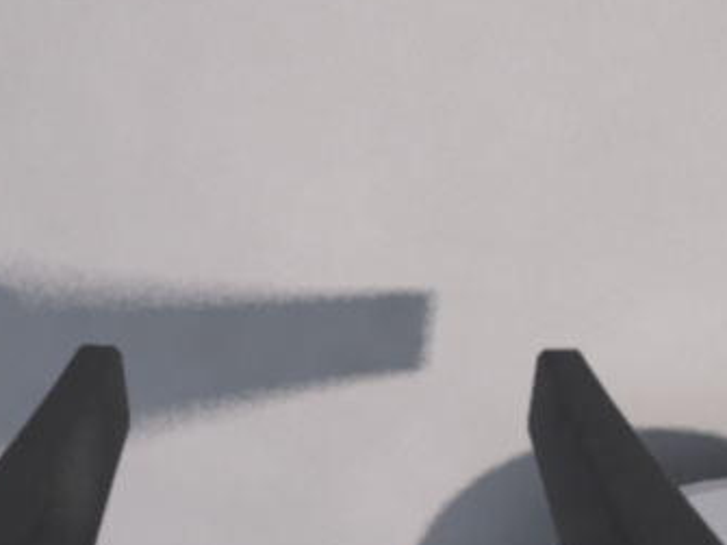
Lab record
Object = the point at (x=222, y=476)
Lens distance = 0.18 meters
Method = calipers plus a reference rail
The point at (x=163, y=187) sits 0.142 meters from the camera.
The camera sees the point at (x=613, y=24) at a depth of 0.127 meters.
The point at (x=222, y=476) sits 0.18 meters from the camera.
